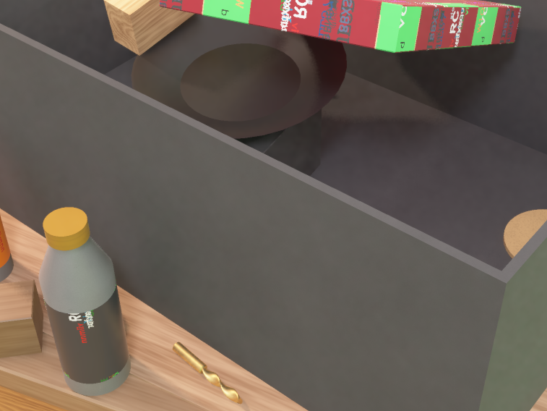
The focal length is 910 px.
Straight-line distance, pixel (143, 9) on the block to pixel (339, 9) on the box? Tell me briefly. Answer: It's about 9.6 inches.
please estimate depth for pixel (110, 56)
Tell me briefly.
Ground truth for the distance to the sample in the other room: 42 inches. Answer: Looks like 40.8 inches.
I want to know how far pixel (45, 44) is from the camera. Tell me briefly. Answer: It's roughly 37.5 inches from the lens.
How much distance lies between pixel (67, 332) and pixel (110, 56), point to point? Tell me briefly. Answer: It's about 18.3 inches.
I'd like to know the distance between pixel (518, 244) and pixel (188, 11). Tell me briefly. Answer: Somewhere around 13.9 inches.
